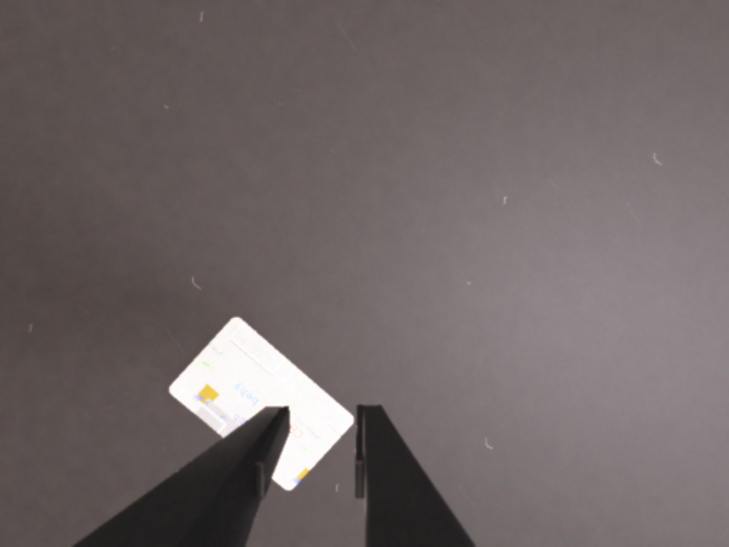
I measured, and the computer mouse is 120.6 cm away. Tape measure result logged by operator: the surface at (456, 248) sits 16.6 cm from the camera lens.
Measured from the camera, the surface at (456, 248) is 16.6 cm away.
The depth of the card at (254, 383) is 16.4 cm.
